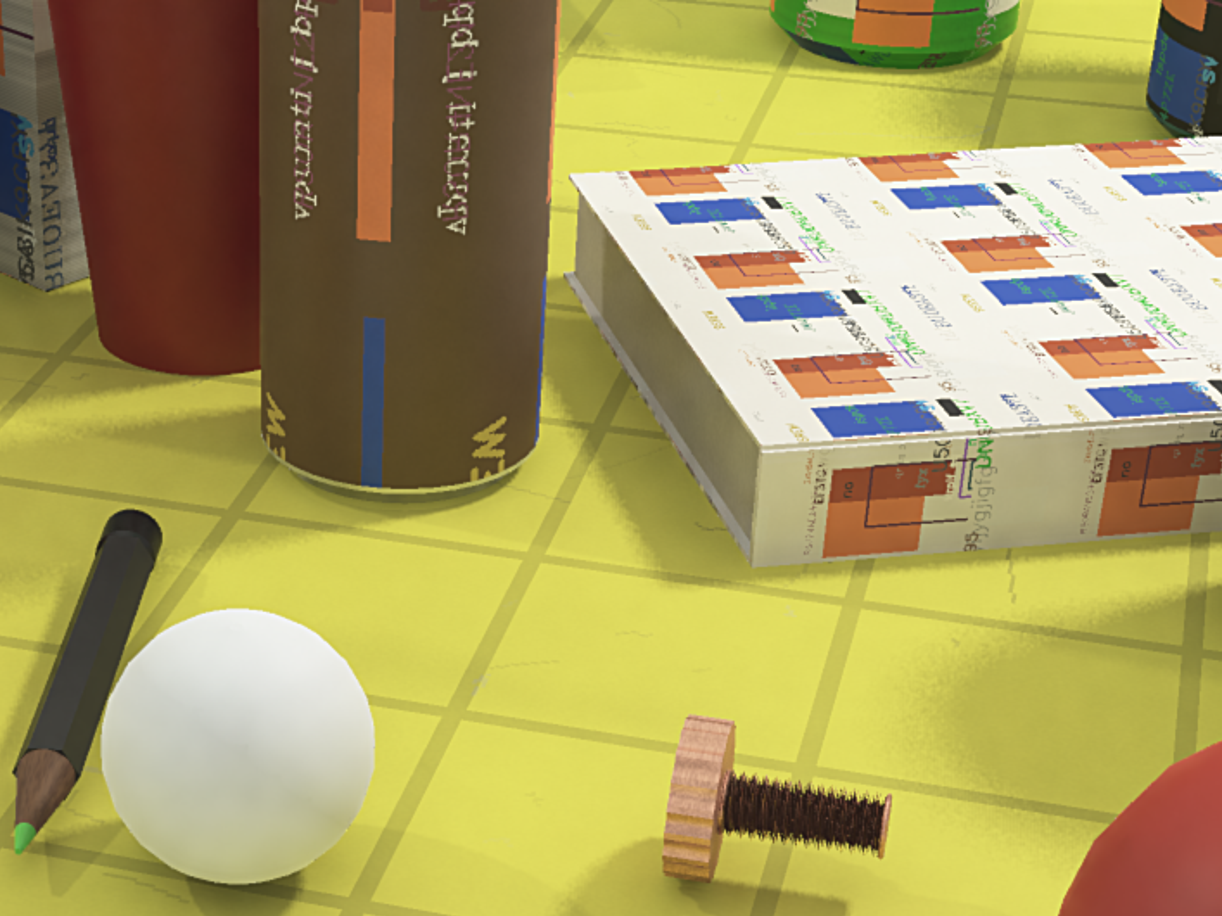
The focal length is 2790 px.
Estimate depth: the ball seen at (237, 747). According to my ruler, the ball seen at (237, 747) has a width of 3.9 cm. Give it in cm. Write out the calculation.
True size = 3.9 cm (given)
Edges: (102, 747), (374, 747)
Size in the image = 374 - 102 = 272 px
Distance from the camera = focal length * true size / size in the image = 2790 * 3.9 / 272 = 40.0 cm
